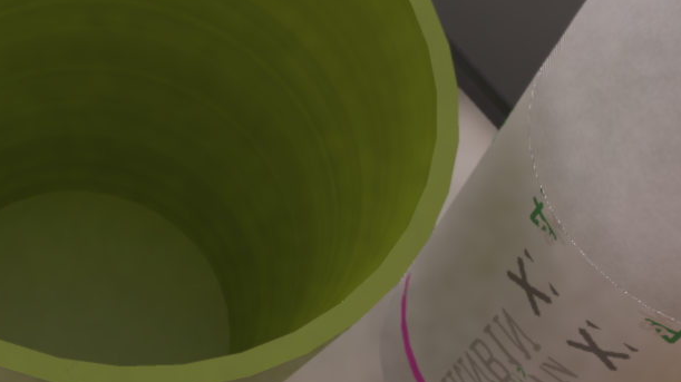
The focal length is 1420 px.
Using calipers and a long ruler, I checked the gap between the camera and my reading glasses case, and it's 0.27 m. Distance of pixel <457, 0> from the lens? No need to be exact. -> about 0.31 m
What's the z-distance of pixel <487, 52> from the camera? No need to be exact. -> about 0.3 m
